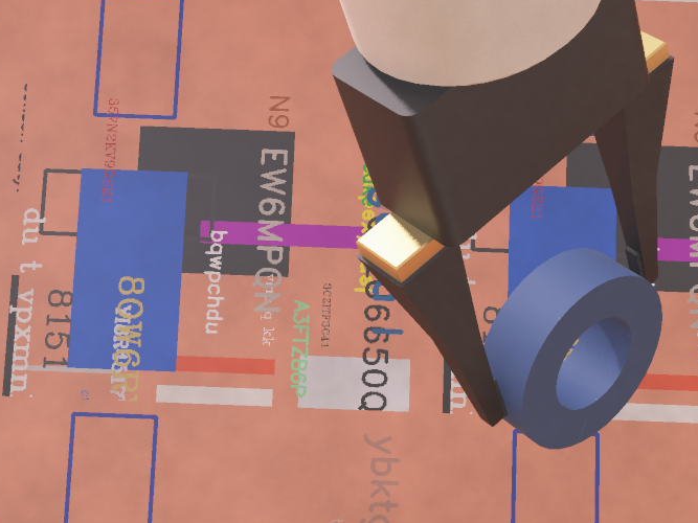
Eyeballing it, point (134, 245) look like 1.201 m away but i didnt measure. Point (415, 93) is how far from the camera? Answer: roughly 0.389 m
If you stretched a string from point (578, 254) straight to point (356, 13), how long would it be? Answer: roughly 0.14 m
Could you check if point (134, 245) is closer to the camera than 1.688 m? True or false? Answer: true
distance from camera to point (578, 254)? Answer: roughly 0.492 m
